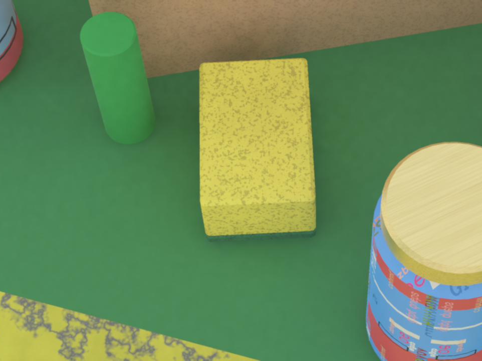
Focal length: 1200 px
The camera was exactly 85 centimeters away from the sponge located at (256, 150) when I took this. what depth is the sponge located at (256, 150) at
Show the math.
Depth ≈ 85.0 cm (your figure)
So the depth is 85.0 cm.
